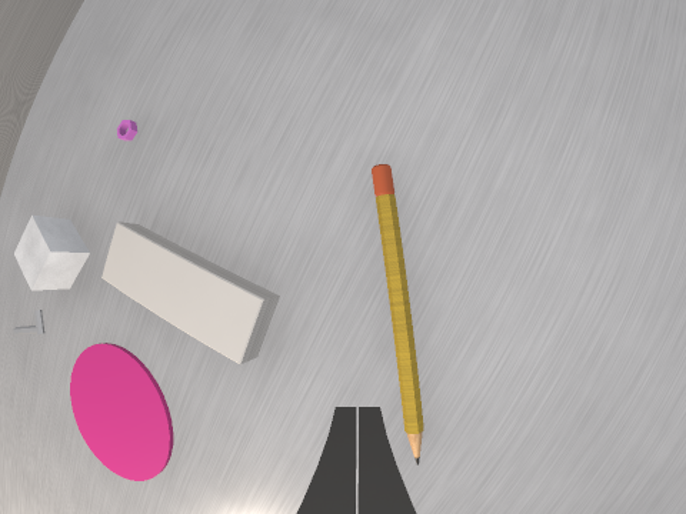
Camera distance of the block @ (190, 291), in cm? ~20.5 centimeters
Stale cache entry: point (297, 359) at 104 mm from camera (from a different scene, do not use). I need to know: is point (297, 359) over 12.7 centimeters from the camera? Yes
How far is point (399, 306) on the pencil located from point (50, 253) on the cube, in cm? ~21.4 centimeters
